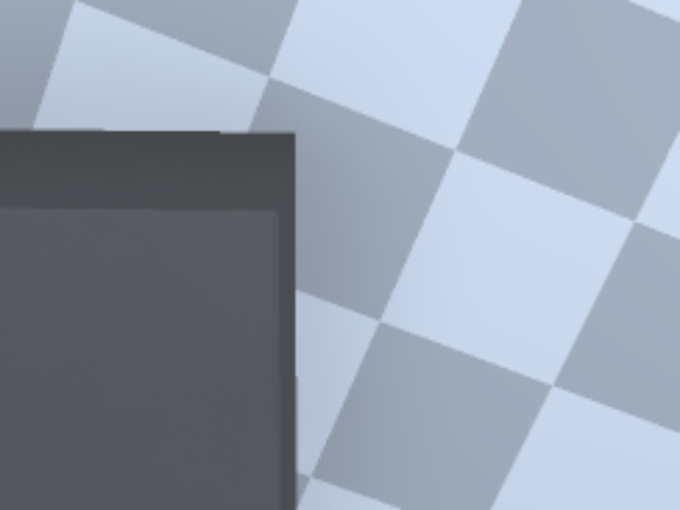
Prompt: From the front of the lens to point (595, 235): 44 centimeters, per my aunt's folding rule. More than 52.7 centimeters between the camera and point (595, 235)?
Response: No.

